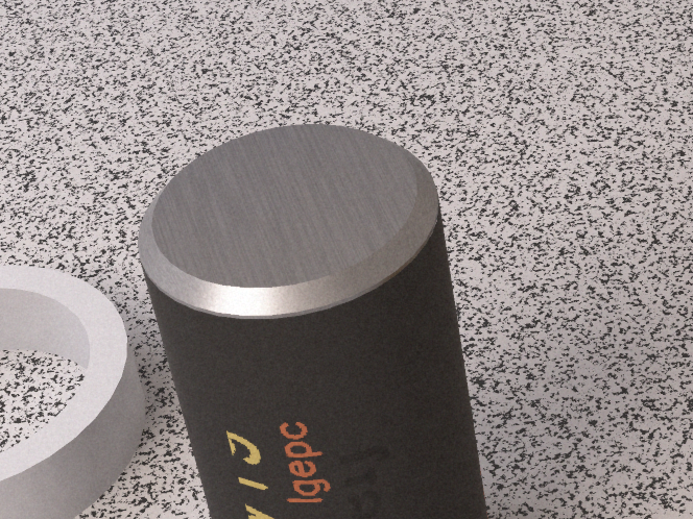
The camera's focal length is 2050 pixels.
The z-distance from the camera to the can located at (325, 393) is 43 cm.
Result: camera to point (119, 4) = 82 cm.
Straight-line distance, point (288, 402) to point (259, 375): 1 cm.
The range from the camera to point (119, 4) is 82 cm.
